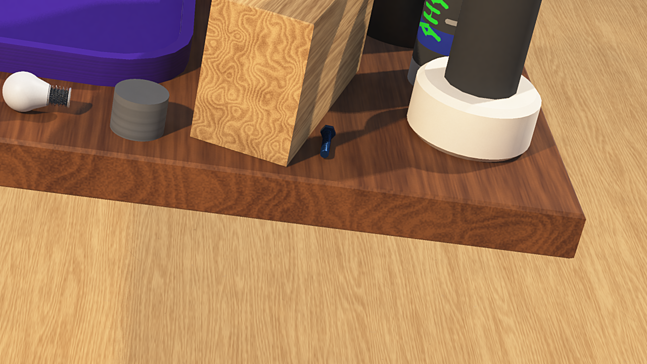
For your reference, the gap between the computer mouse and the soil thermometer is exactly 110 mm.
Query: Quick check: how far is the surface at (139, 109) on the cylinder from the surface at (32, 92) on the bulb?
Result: around 59 mm
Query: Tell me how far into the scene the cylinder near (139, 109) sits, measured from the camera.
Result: around 825 mm
